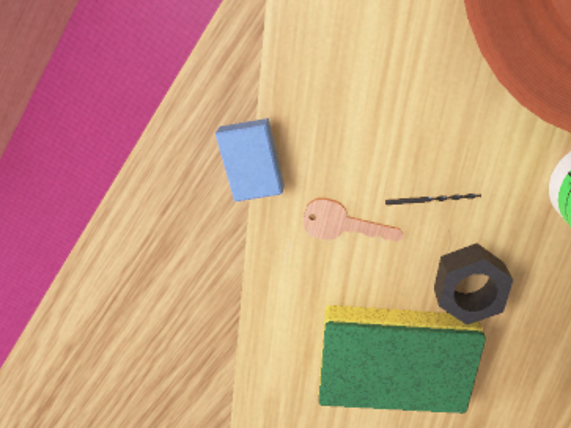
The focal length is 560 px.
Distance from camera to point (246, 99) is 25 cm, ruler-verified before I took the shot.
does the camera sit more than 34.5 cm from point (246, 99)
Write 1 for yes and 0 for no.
0
